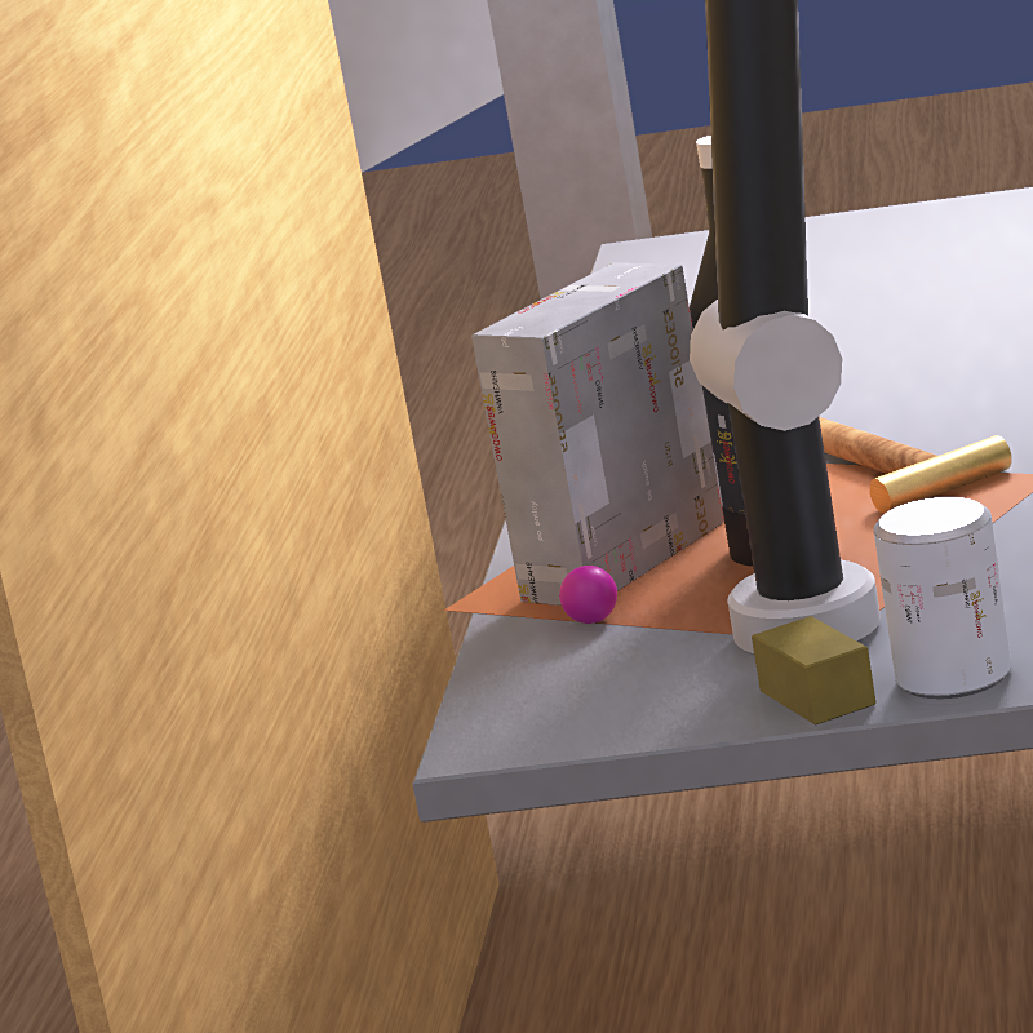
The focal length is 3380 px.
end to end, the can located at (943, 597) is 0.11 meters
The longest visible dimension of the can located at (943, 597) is 0.11 meters.
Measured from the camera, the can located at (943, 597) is 1.83 meters away.
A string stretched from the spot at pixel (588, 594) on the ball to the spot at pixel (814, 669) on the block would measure 0.23 meters.
